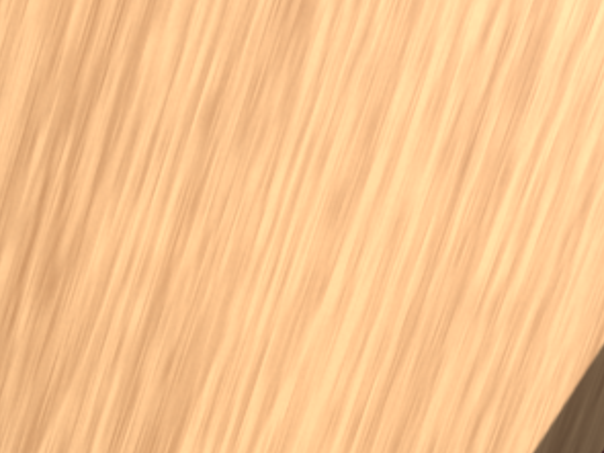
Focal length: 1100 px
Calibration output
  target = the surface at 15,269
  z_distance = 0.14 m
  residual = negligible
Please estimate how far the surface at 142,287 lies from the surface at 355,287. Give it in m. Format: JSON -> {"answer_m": 0.026}
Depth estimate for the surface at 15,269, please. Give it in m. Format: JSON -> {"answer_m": 0.14}
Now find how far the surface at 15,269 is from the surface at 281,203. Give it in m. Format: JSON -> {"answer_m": 0.034}
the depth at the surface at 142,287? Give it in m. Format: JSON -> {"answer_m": 0.138}
